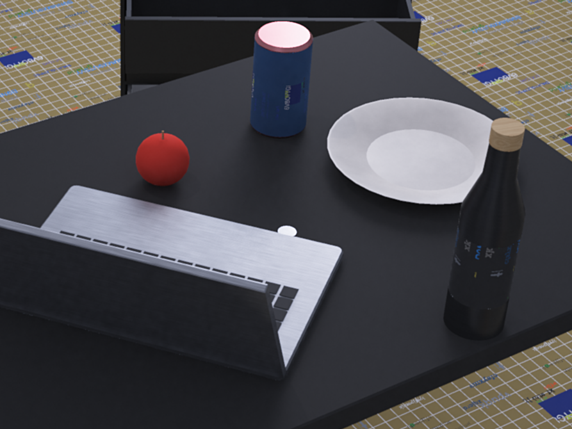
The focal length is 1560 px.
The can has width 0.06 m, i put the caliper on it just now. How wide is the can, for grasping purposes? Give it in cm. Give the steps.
Real size = 6.0 cm (from the question)
So the width is 6.0 cm.
